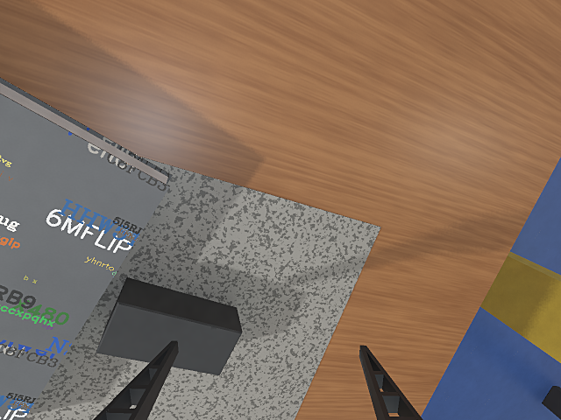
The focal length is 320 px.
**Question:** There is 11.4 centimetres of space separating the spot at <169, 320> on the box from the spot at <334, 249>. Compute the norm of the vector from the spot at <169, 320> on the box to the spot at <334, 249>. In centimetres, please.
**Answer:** The spot at <169, 320> on the box and the spot at <334, 249> are 11.4 centimetres apart.

